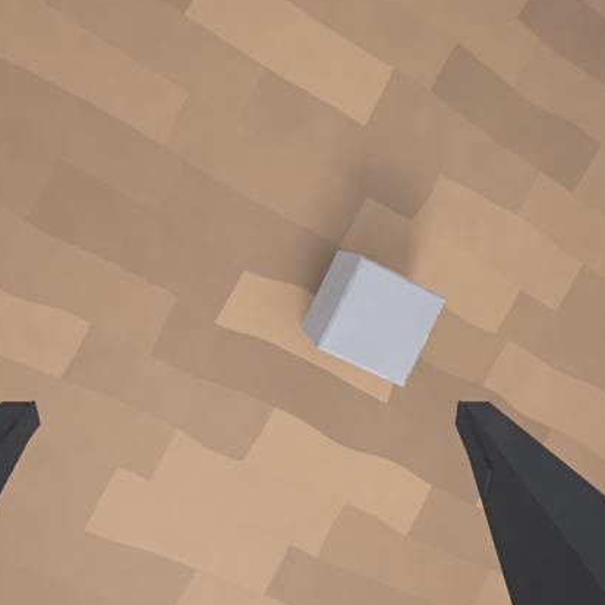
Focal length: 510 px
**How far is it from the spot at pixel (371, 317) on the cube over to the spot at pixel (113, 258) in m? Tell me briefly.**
roughly 0.123 m

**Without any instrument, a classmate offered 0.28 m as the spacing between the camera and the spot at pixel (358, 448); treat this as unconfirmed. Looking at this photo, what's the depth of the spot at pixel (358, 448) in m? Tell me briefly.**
Roughly 0.277 m.

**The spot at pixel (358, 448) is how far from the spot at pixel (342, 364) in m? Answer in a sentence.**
My estimate is 0.048 m.

